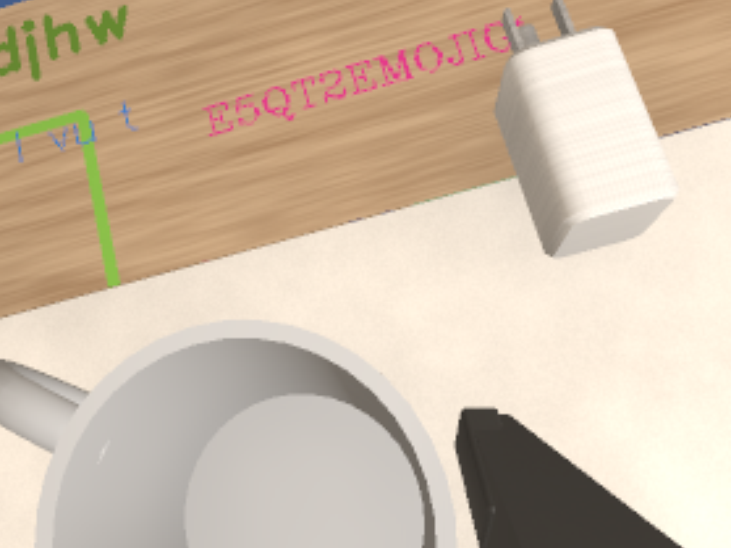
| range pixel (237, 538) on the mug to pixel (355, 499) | 1.2 inches |
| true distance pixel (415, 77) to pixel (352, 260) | 2.2 inches |
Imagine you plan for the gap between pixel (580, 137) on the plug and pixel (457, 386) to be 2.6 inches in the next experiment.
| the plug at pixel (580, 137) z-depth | 8.1 inches |
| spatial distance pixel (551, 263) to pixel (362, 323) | 2 inches |
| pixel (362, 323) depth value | 9.4 inches |
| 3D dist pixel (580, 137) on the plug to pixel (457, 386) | 2.7 inches |
